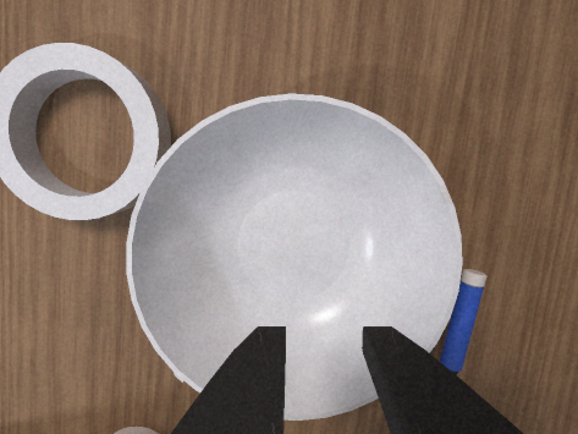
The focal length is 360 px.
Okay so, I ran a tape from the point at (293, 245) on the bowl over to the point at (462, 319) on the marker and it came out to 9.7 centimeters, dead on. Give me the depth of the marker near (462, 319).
Depth: 18.8 centimeters.
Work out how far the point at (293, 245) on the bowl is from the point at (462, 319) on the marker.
9.7 centimeters, as you mentioned.
